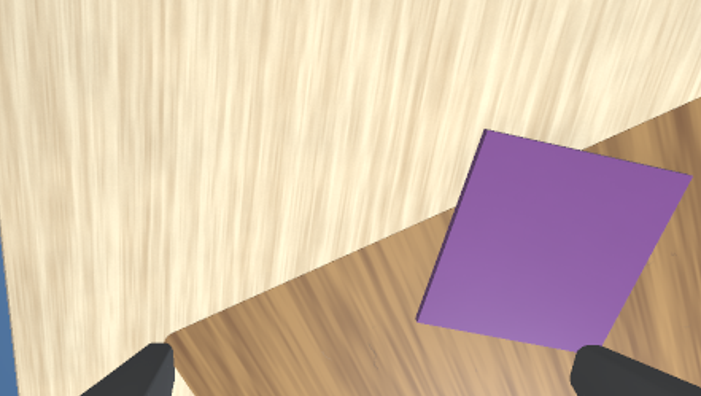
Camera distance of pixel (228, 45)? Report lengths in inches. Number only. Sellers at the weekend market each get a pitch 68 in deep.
9.5

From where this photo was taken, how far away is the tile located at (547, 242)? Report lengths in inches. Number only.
11.3

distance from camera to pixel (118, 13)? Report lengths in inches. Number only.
9.1

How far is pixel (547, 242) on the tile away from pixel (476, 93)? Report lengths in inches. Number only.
3.4

